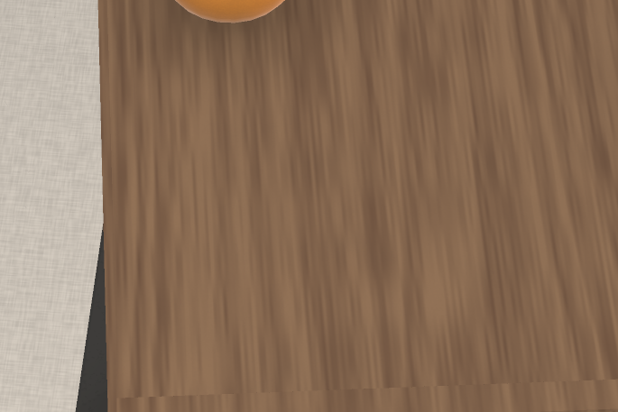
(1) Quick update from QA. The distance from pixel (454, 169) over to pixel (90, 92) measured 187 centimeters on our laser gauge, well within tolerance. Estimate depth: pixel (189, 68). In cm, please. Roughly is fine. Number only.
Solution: 118
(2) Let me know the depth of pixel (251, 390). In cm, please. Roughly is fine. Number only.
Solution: 107
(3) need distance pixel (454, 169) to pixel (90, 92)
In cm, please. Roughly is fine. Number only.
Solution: 187
